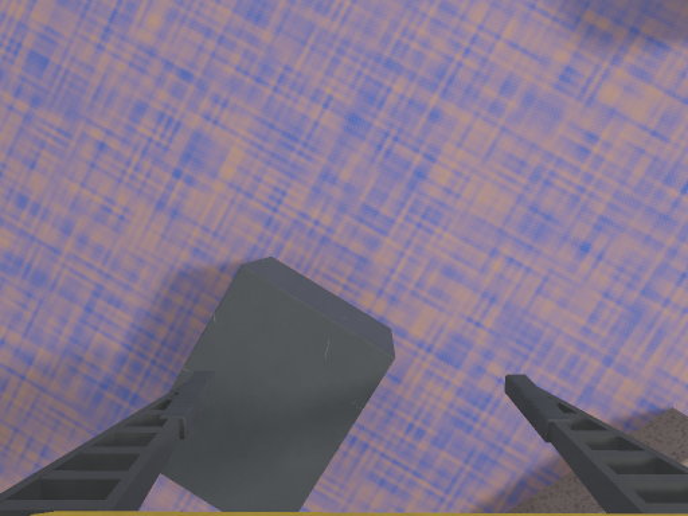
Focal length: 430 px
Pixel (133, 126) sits 249 mm from the camera.
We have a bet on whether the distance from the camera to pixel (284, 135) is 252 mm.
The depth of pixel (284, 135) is 243 mm.
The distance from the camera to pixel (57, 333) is 262 mm.
